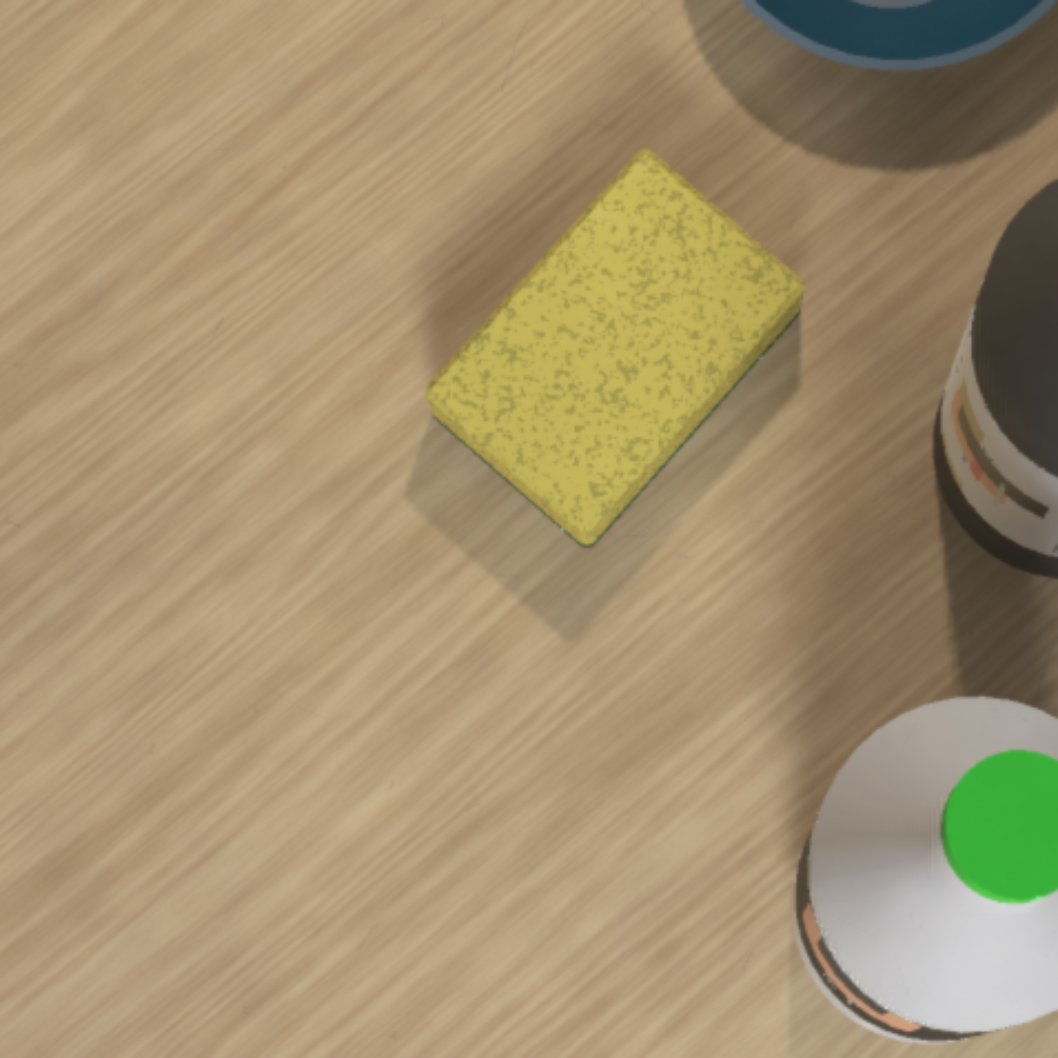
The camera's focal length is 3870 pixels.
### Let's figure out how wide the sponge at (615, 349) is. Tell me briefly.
The physical width of the sponge at (615, 349) comes out to 2.5 inches.

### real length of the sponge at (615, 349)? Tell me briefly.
The span of the sponge at (615, 349) along its longest direction is 3.7 inches.

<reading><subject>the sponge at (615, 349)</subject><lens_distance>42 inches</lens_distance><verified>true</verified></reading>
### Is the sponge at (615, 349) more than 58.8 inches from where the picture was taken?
No

